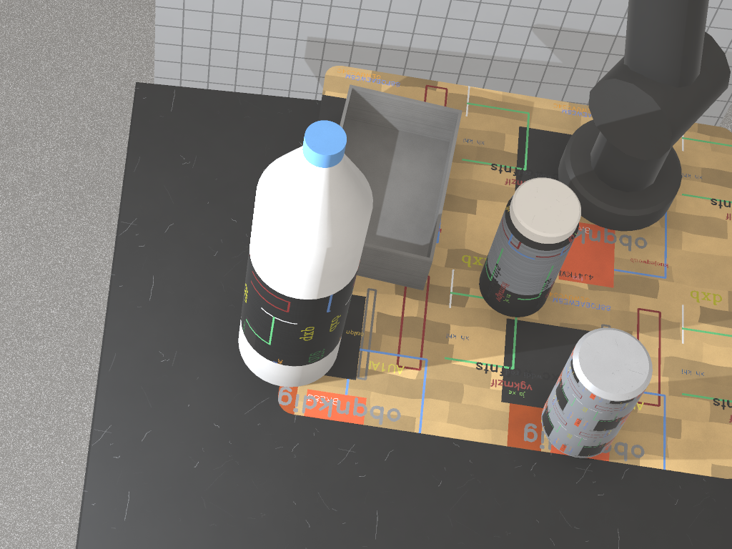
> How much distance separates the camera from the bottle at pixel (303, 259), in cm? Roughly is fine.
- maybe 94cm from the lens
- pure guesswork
117cm.
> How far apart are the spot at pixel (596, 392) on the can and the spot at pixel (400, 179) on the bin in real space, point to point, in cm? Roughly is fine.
32cm.
